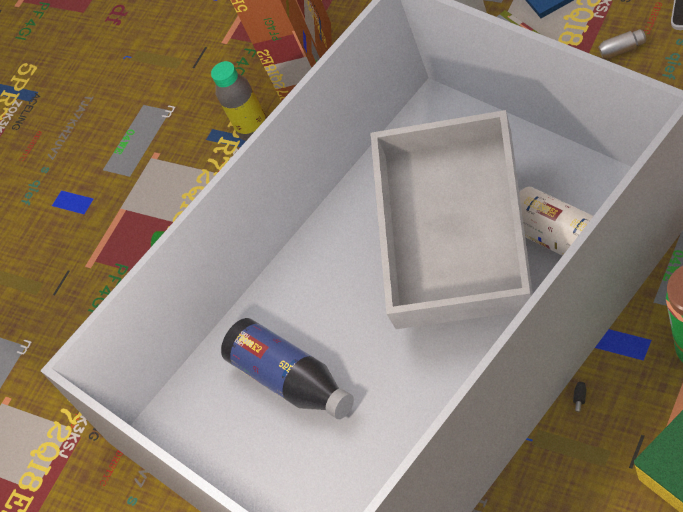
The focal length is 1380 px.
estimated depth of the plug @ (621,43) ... 5.4ft
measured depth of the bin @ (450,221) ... 5ft
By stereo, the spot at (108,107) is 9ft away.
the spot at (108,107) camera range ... 9ft
